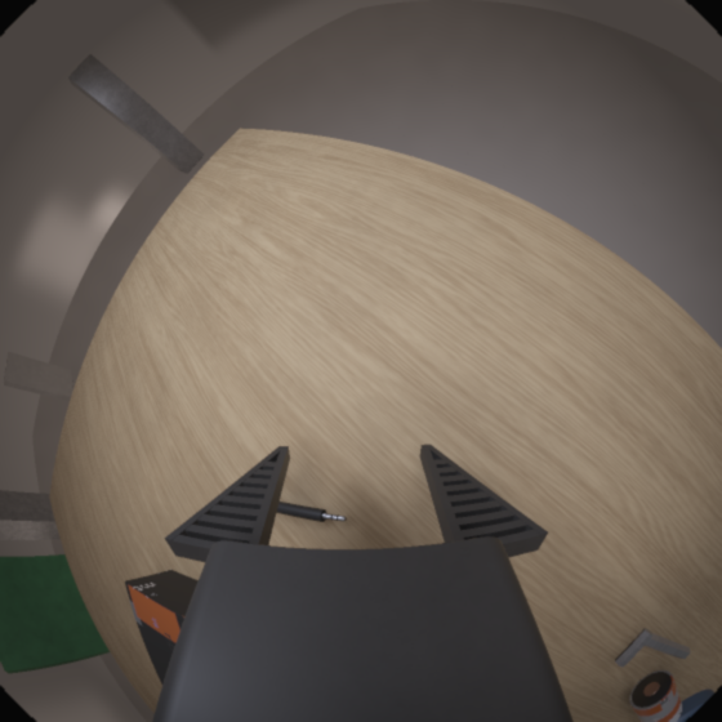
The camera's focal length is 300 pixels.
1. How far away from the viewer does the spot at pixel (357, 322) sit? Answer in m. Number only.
0.184
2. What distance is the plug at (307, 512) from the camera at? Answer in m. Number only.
0.159
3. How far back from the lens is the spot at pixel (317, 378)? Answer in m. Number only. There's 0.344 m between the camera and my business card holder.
0.185
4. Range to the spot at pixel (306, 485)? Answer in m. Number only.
0.171
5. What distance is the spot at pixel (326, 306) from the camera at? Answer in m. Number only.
0.196
